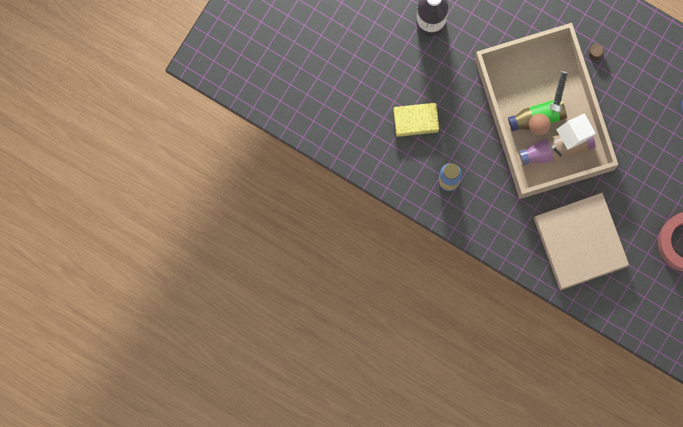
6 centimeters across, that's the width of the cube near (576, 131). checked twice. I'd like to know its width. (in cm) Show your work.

Physical span ≈ 6.0 cm (given)
Answer: 6.0 cm
